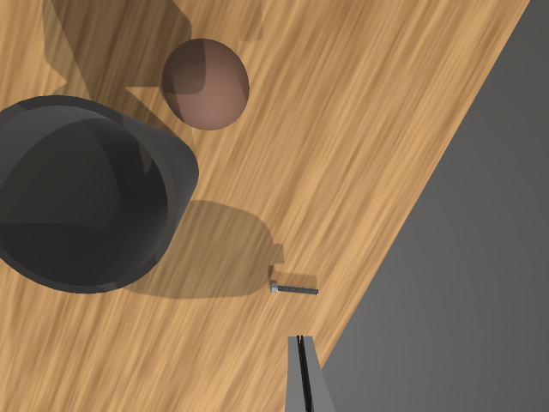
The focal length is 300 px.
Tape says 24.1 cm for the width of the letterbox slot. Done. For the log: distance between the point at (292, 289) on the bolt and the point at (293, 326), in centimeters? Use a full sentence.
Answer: As the crow flies, the point at (292, 289) on the bolt to the point at (293, 326) is 3.1 cm.
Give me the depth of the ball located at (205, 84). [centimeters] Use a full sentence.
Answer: The depth of the ball located at (205, 84) is 13 cm.
